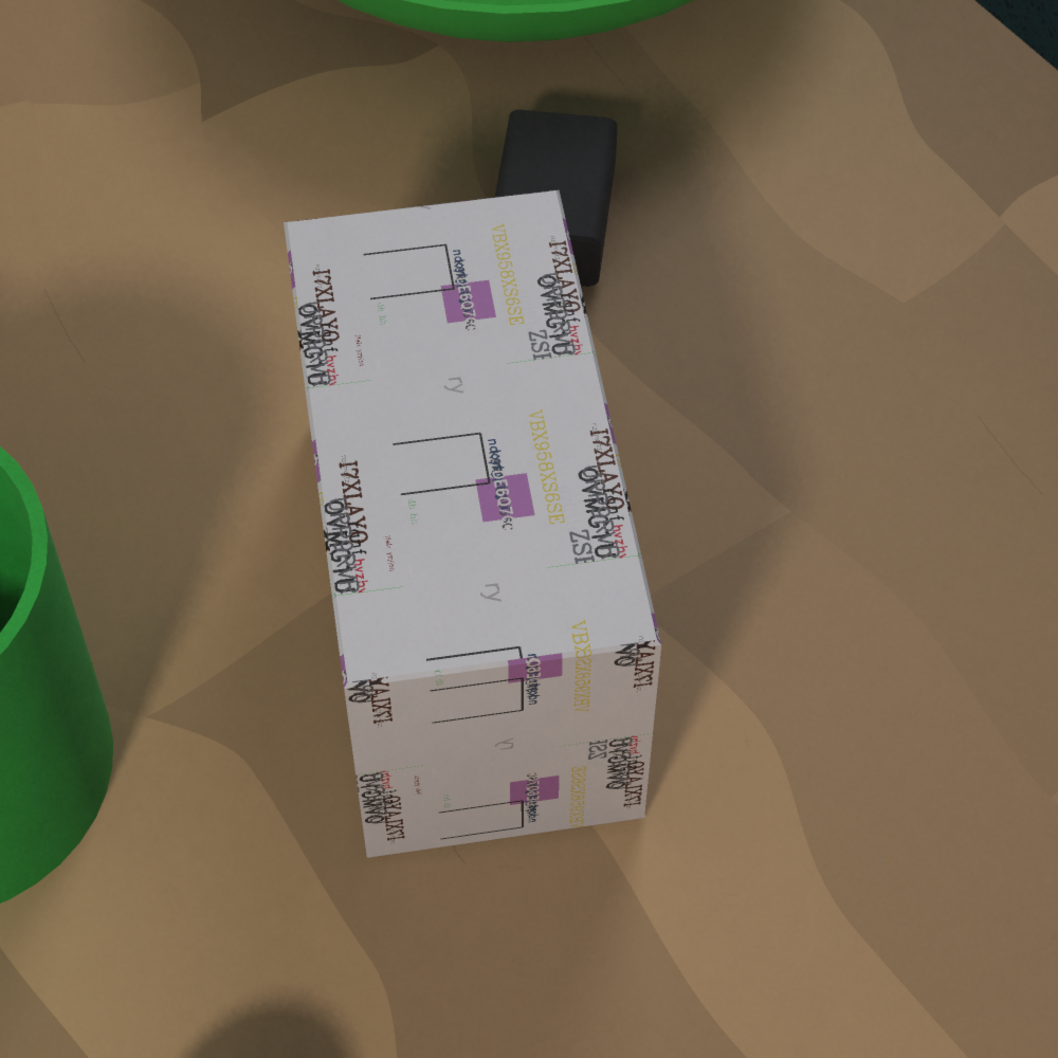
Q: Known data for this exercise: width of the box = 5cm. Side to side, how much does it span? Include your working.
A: Physical size ≈ 5.0 cm (as stated)
There's nothing to calculate: the width is 5.0 cm.
